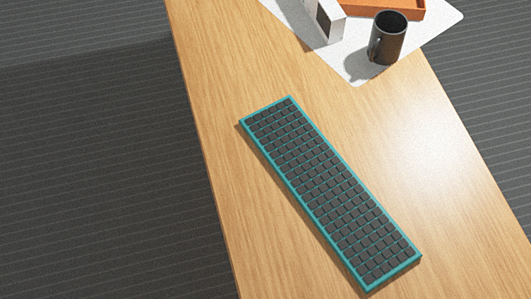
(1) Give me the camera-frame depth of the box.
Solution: Roughly 1.47 m.
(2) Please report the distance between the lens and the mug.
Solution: About 1.41 m.
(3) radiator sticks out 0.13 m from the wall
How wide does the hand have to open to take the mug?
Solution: Something like 0.07 m.
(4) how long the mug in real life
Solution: About 0.12 m.
